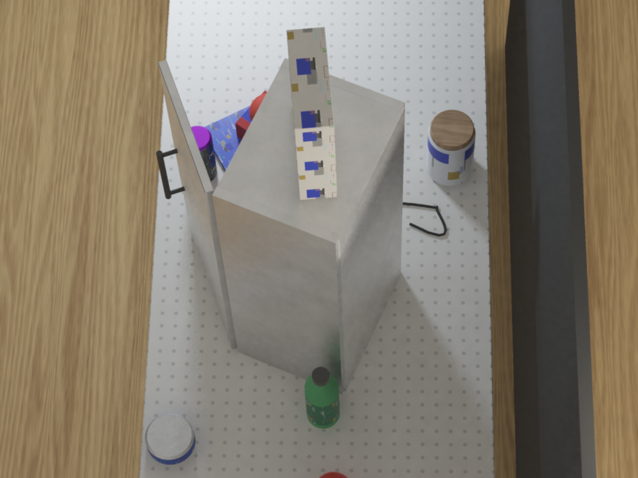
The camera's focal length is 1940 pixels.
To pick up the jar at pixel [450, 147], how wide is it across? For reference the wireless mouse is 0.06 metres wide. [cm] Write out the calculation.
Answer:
Distance ≈ 346.4 cm
Endpoints: (427, 146), (473, 149)
Apparent size = √((473 - 427)² + (149 - 146)²) = 46 px
Physical size = distance × apparent size / focal length = 346.4 × 46 / 1940 = 8.2 cm
